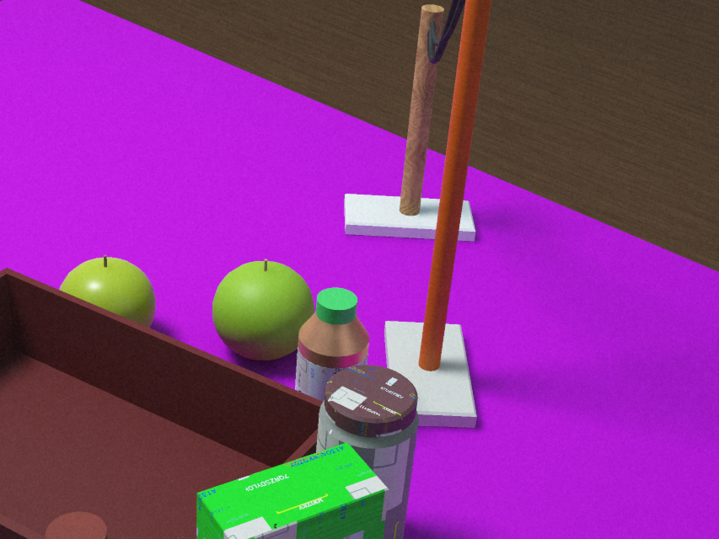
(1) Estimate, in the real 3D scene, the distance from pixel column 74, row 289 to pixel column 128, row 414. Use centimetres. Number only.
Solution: 11.2
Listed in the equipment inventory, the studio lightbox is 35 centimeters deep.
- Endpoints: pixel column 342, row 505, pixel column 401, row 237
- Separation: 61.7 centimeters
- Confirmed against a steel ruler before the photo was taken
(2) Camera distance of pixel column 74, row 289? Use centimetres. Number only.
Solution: 95.3
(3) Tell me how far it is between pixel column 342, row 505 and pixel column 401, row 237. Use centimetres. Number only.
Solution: 61.7
